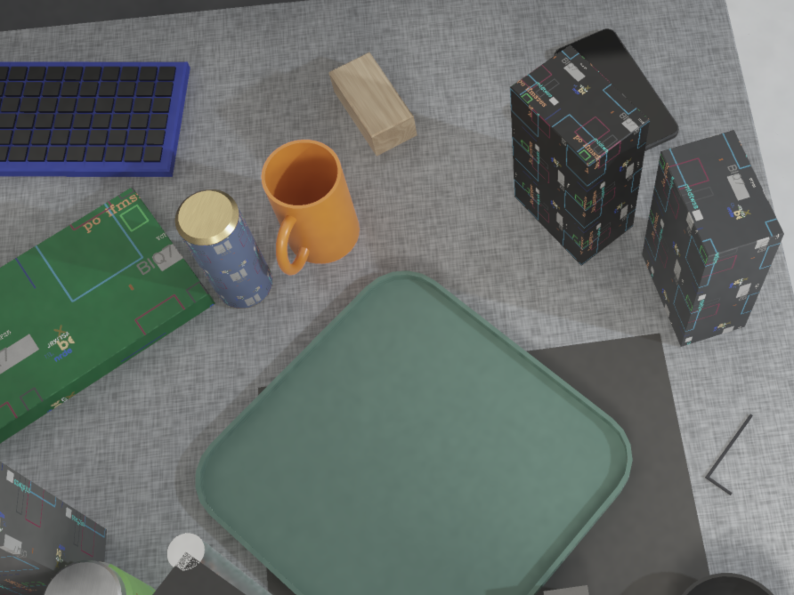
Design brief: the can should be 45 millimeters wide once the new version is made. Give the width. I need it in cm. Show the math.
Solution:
Distance ≈ 93.6 cm
Endpoints: (198, 262), (252, 235)
Span in pixels = √((252 − 198)² + (262 − 235)²) = 60 px
Focal length ≈ 1110 px
Physical span = distance × span in pixels / focal length = 93.6 × 60 / 1110 = 5.1 cm
